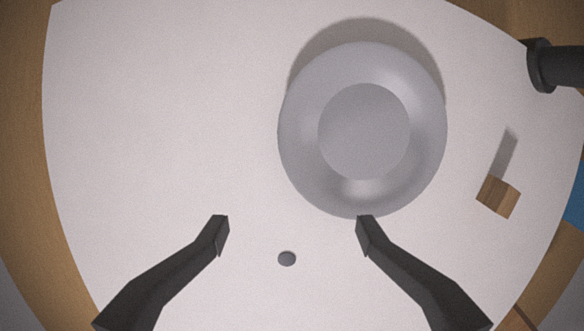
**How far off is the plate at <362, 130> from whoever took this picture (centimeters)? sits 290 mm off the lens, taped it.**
29 cm

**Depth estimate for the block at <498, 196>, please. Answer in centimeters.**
27.6 cm

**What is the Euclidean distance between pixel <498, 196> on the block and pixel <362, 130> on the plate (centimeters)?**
25.6 cm

